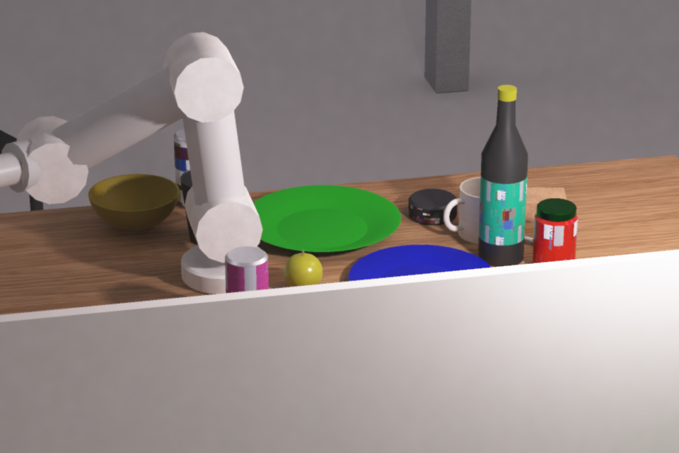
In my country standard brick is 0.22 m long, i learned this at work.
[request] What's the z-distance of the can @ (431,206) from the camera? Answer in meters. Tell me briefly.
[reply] The camera is separated from the can @ (431,206) by 3.41 m.
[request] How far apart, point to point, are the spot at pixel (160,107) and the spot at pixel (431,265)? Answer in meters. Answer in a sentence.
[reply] Going straight from the spot at pixel (160,107) to the spot at pixel (431,265) covers 0.53 m.
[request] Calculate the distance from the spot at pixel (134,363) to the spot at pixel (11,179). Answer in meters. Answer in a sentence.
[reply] A straight line from the spot at pixel (134,363) to the spot at pixel (11,179) would be 0.62 m long.
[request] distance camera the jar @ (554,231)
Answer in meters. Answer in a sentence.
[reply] The range from the camera to the jar @ (554,231) is 3.2 m.
